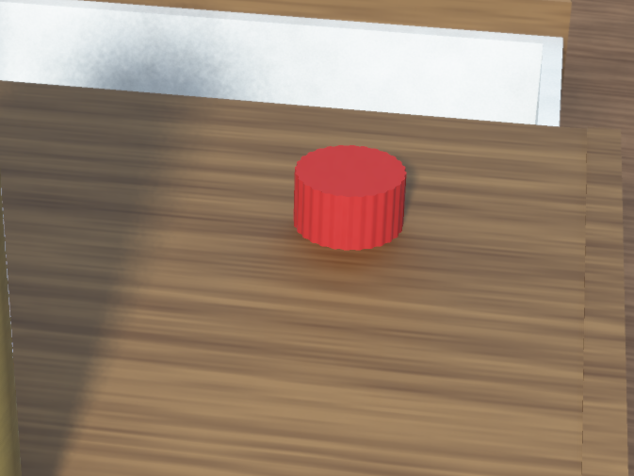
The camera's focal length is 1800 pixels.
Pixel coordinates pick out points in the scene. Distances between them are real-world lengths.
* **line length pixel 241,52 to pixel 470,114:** 10 centimetres
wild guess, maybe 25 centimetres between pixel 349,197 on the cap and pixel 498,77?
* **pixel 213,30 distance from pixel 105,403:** 32 centimetres
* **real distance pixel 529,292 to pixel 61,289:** 13 centimetres
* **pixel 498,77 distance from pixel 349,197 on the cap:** 24 centimetres
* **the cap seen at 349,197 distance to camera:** 52 centimetres
